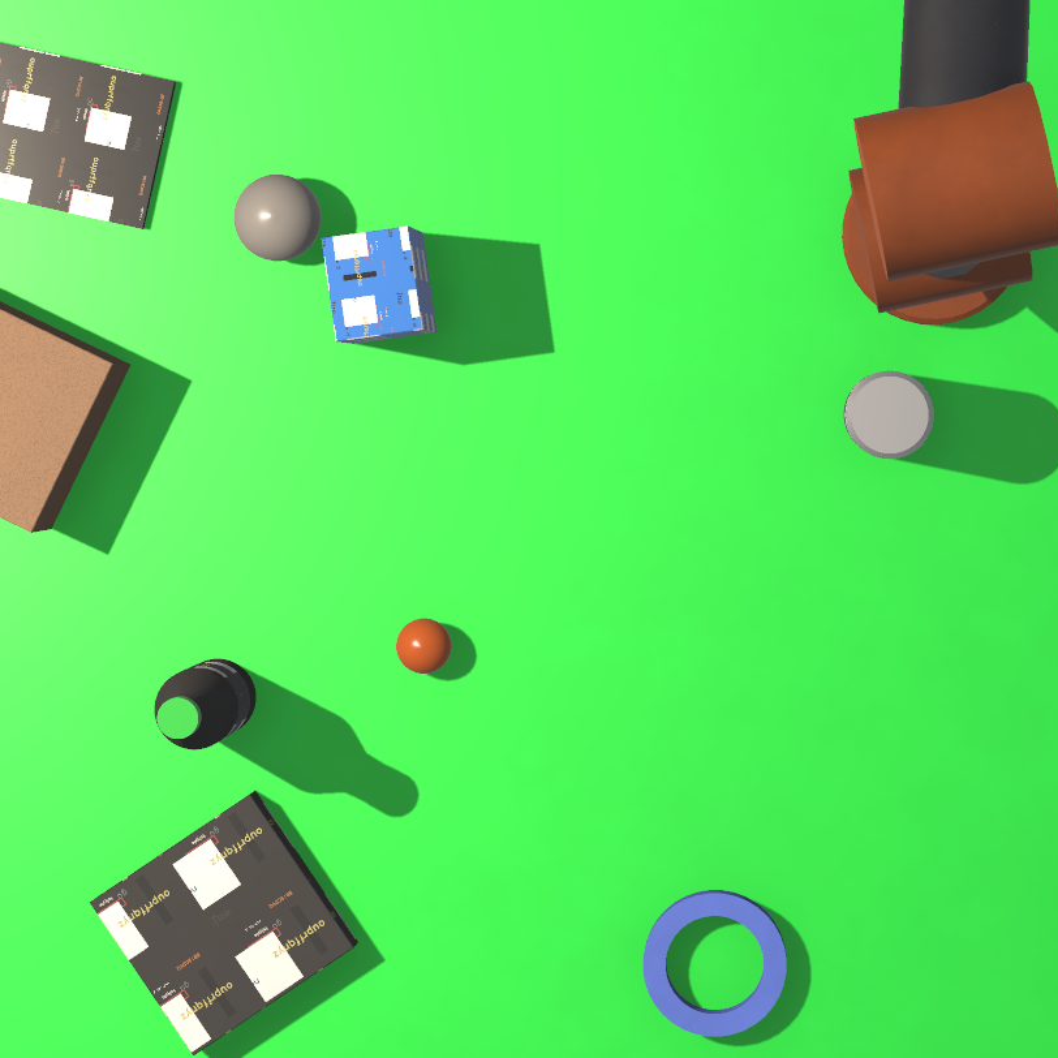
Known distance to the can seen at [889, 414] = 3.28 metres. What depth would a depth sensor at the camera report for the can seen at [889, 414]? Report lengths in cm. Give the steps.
Distance from the camera = 328.0 cm (from the question)
There's nothing to calculate: the depth is 328.0 cm.
